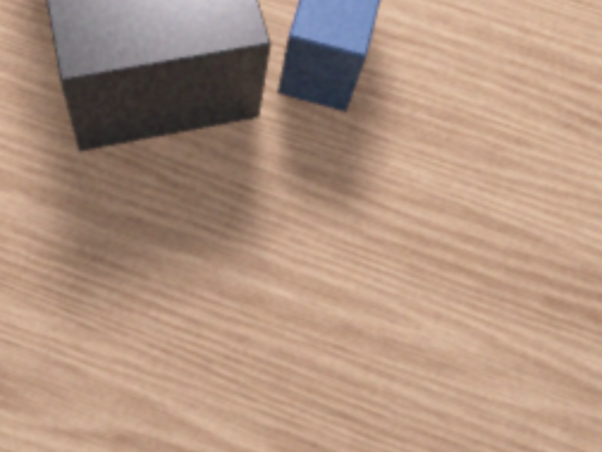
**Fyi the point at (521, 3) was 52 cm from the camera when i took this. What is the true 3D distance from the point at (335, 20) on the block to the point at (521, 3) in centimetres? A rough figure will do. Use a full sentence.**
Going straight from the point at (335, 20) on the block to the point at (521, 3) covers 14 cm.

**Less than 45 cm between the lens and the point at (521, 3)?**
no

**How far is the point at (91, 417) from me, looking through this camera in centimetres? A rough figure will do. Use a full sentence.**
The point at (91, 417) has a depth from the camera of 42 cm.

